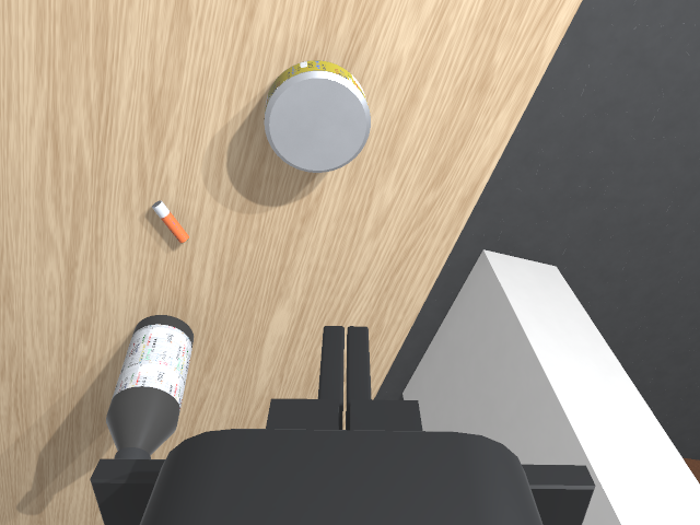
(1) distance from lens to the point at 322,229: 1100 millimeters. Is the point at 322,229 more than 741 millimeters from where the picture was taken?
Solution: Yes
